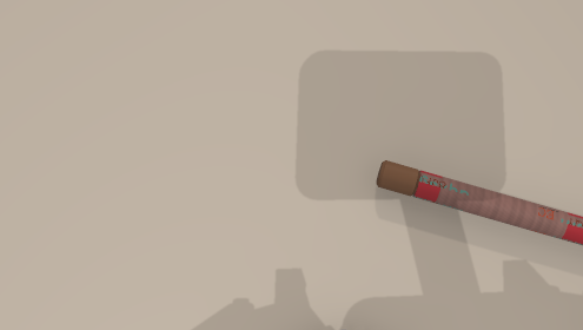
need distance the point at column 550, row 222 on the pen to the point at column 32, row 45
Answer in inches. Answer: Roughly 7.8 inches.
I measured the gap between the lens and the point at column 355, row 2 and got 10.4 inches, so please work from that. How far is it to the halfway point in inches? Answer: It works out to 5.2 inches.
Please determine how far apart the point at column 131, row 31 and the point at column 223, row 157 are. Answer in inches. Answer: It comes to 2.3 inches.
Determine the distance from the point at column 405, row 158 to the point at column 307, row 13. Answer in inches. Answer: It comes to 2.6 inches.
